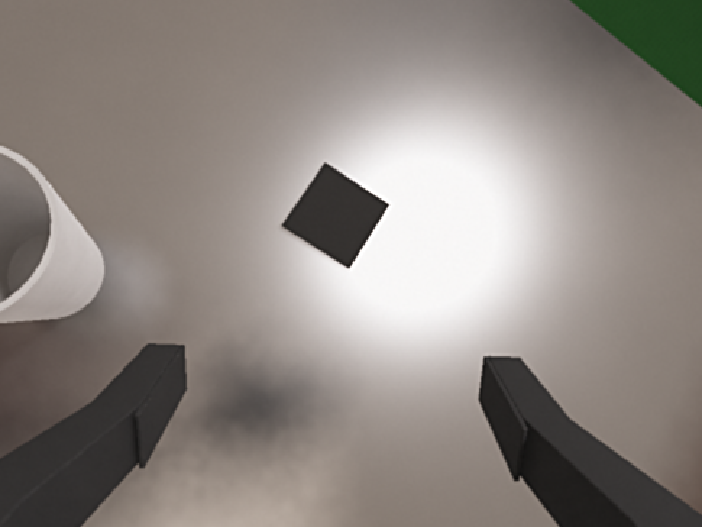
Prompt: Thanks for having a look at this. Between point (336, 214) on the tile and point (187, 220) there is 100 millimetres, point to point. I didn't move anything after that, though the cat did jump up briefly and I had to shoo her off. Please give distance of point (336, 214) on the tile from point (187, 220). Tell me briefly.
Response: 100 millimetres, going by the figure you gave.

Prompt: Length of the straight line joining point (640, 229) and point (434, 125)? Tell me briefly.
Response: I get 177 millimetres.

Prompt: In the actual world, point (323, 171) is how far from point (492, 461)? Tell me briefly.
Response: It comes to 224 millimetres.

